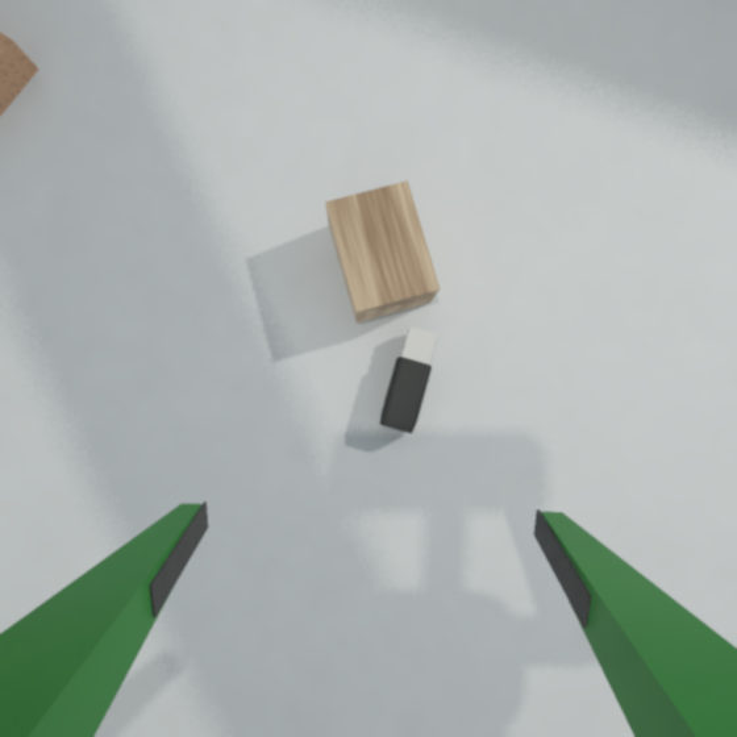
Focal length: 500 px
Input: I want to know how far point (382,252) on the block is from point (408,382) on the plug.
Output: 6.2 cm
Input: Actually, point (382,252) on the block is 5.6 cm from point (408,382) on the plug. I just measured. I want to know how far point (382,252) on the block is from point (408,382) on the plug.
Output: 5.6 cm
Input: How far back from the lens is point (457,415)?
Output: 22.6 cm
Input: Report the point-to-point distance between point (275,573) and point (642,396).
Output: 18.5 cm
